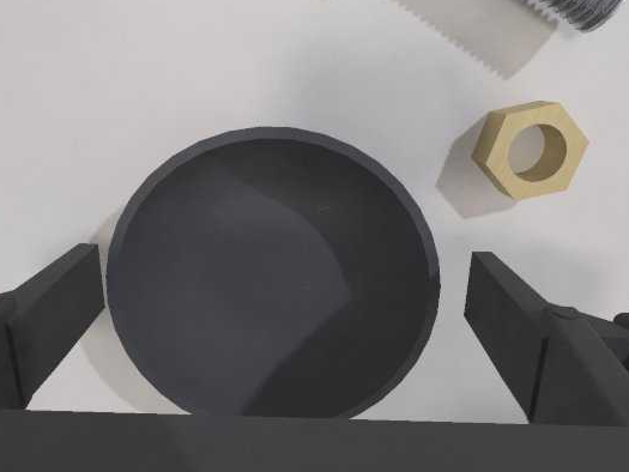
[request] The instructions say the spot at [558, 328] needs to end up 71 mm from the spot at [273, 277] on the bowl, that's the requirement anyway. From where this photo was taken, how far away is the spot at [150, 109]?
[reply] Roughly 155 mm
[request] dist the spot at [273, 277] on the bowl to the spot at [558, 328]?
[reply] Roughly 94 mm
